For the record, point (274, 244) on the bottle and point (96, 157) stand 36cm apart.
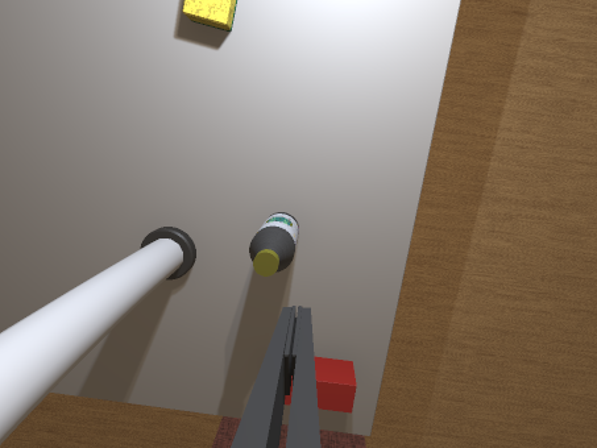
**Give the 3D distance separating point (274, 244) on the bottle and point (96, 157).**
36cm

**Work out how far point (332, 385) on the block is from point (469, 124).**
125.3cm

